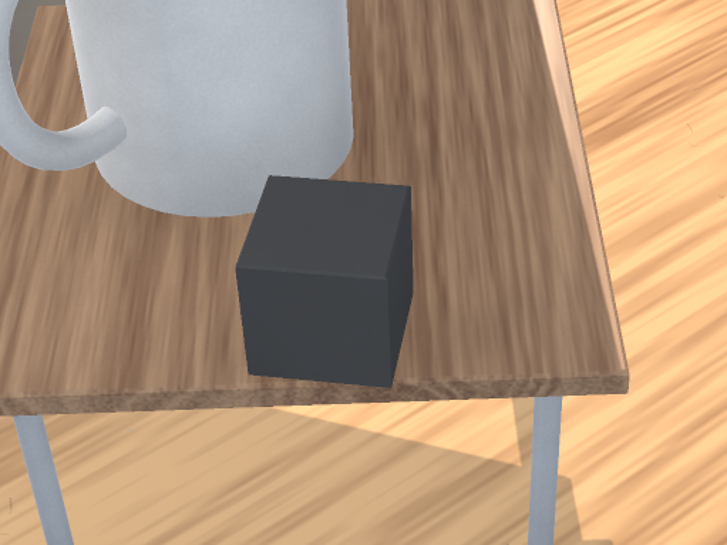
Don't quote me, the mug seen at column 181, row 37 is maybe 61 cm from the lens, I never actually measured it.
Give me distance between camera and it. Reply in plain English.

Roughly 38 cm.

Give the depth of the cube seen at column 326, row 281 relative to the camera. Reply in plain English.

Estimated at 34.5 cm.

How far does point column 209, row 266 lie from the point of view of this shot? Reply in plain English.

40 cm from the camera.

